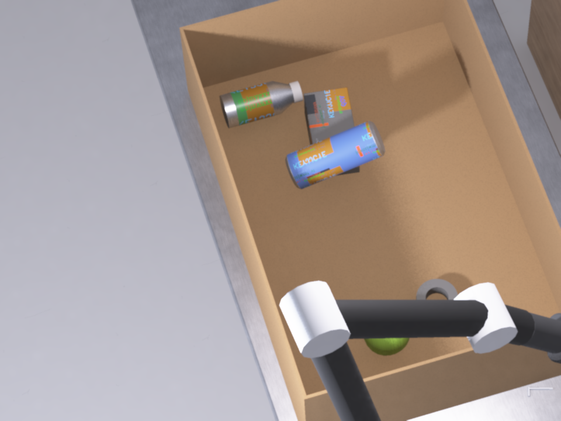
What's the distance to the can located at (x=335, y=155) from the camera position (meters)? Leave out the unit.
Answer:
3.2
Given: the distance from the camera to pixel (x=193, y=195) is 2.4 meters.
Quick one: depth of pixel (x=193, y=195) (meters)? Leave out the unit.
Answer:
2.4
